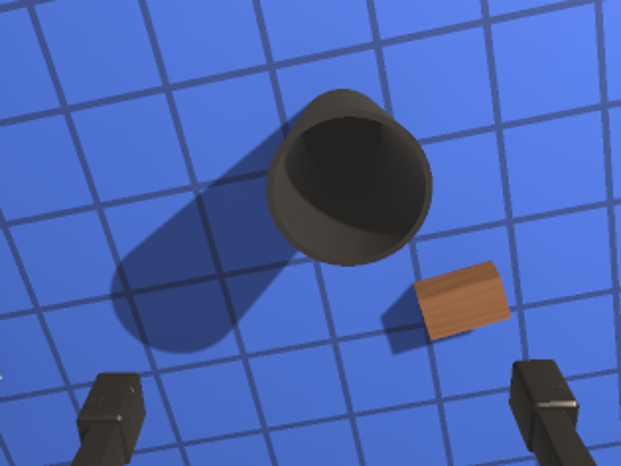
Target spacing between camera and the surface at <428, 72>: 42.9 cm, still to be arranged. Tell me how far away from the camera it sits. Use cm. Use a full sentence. Seen from the camera, the surface at <428, 72> lies at a depth of 35.3 cm.
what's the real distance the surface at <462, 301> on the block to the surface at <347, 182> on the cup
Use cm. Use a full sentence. Going straight from the surface at <462, 301> on the block to the surface at <347, 182> on the cup covers 9.6 cm.
